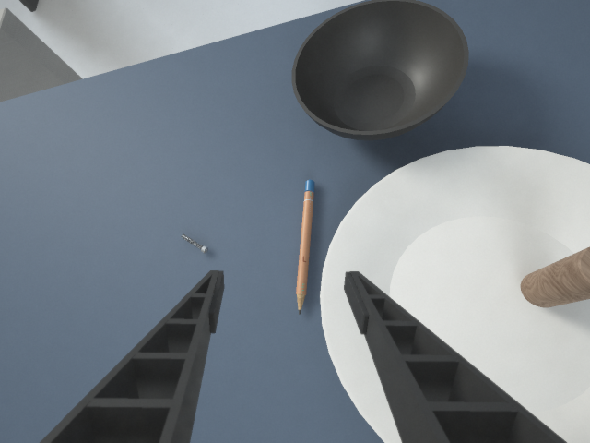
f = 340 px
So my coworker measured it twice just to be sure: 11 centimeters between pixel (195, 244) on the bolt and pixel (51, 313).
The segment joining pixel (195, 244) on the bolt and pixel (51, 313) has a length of 11 centimeters.
